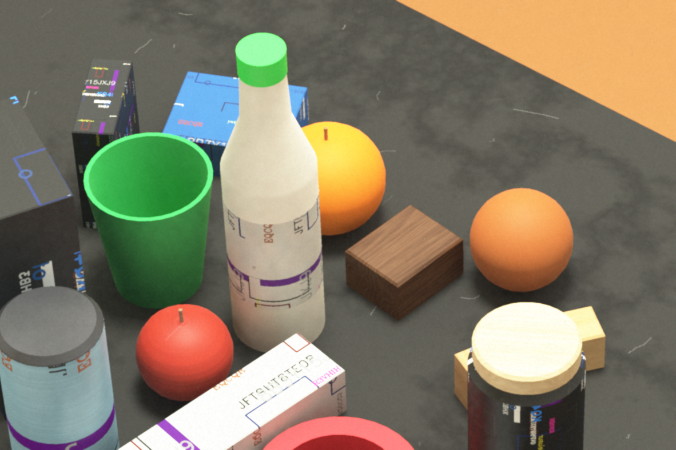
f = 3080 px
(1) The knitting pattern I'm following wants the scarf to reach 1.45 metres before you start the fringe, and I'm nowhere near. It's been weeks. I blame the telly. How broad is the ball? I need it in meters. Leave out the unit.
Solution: 0.07
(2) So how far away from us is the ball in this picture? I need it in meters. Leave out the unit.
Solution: 1.95
